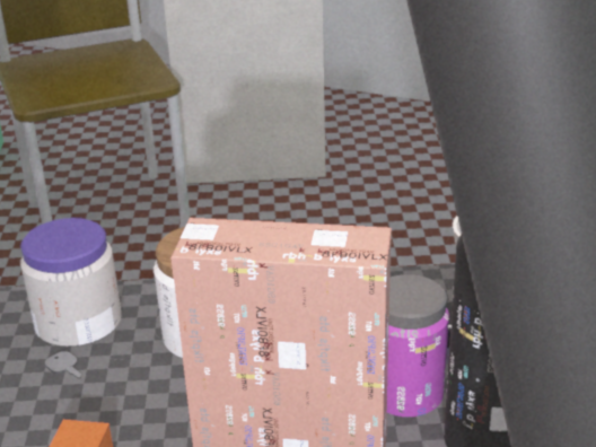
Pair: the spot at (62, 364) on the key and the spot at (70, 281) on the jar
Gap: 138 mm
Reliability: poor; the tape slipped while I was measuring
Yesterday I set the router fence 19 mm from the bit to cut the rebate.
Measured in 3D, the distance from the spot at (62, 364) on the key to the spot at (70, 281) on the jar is 80 mm.
